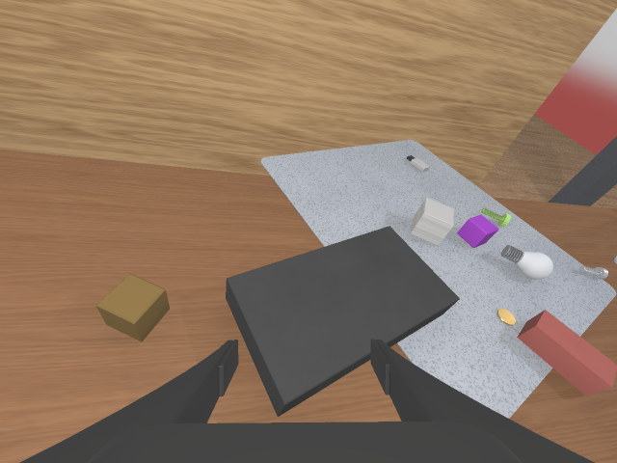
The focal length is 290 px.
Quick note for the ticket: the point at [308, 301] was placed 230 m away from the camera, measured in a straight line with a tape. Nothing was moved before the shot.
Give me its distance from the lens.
It looks closer to 227 millimeters, so I'd double-check that 230 m.
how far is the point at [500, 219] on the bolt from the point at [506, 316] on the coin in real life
174 millimeters.
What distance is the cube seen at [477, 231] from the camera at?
362 millimeters.
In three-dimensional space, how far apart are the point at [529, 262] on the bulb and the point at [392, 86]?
517 millimeters.
